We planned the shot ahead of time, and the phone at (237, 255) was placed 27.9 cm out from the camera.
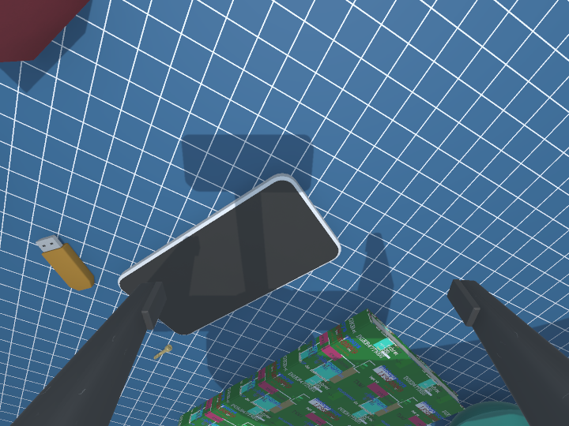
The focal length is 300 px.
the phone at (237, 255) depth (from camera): 27.9 cm
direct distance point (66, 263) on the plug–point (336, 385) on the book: 32 cm
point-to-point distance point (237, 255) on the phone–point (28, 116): 19.3 cm
